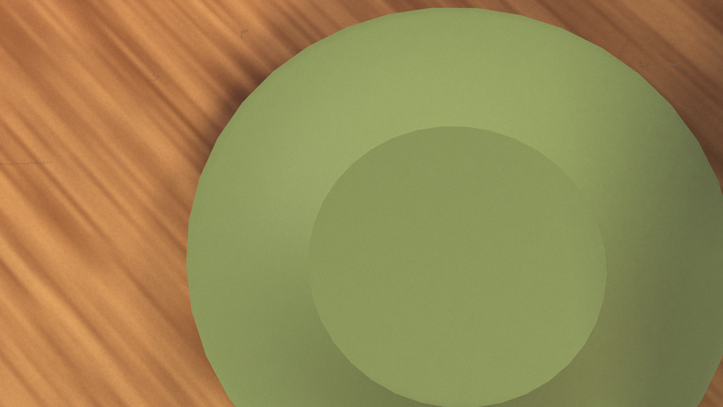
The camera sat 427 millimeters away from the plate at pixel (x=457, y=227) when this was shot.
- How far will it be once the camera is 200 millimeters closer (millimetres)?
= 227
